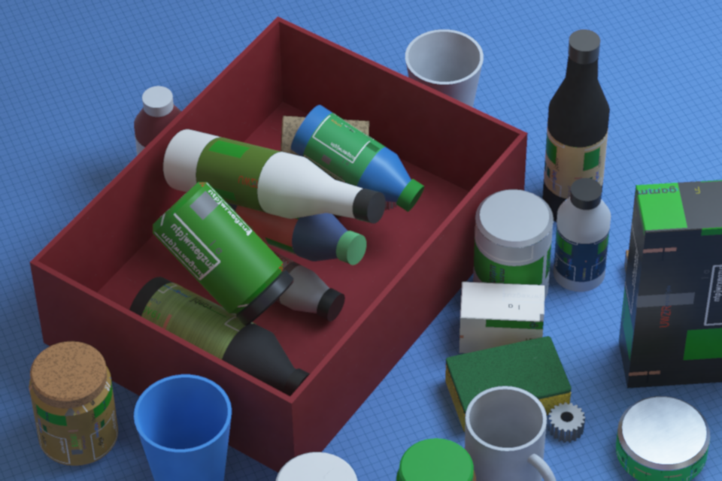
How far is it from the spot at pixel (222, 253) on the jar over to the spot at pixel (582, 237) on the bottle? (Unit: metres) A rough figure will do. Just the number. 0.4
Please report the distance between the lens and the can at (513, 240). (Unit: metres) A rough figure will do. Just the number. 2.3
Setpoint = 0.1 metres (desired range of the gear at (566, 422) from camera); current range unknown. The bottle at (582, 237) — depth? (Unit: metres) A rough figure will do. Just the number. 2.3
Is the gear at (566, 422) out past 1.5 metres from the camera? yes
